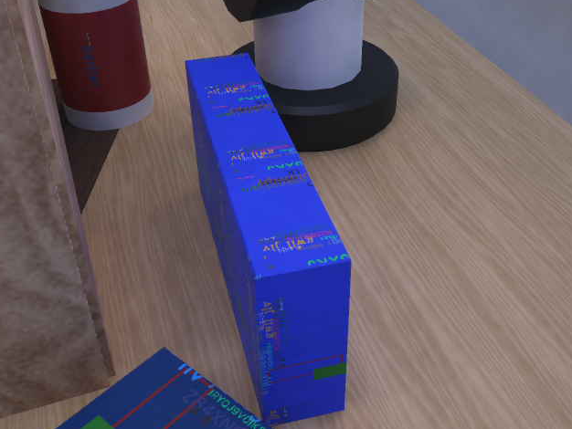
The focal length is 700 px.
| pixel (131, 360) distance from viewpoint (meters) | 0.335 |
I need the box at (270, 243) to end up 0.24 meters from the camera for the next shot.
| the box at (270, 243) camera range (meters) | 0.263 |
